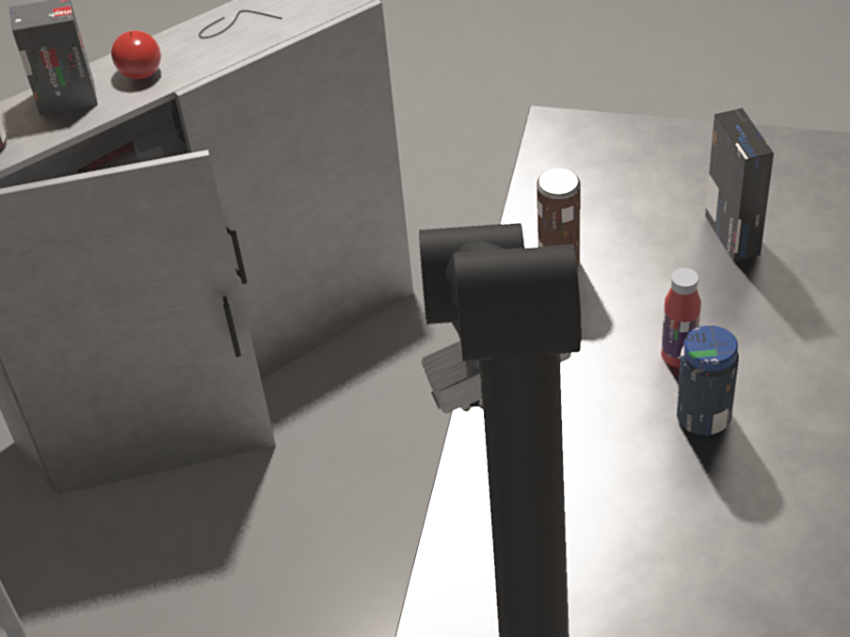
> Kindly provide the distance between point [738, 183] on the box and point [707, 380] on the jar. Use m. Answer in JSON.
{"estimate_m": 0.31}
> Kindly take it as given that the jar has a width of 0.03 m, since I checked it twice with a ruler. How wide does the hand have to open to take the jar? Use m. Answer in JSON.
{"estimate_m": 0.03}
